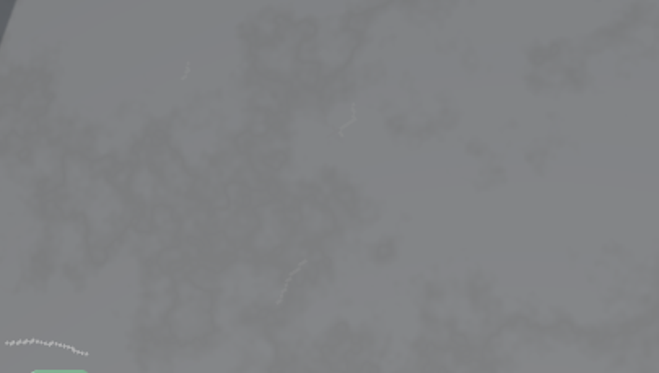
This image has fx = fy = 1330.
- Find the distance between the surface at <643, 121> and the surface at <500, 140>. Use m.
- 0.03 m
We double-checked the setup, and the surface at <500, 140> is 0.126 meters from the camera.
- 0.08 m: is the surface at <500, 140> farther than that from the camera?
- yes
